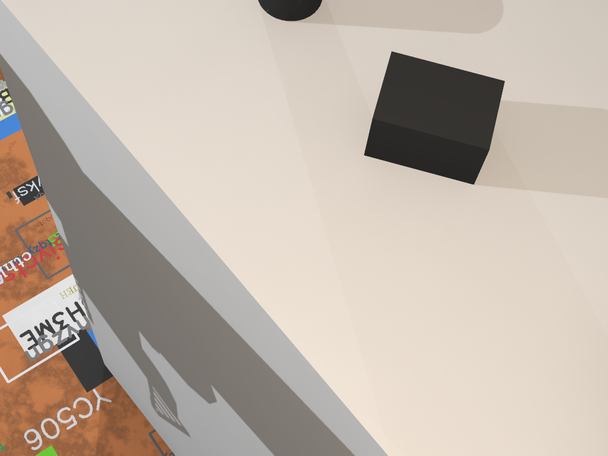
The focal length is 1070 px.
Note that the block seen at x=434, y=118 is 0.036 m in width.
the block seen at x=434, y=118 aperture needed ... 0.036 m
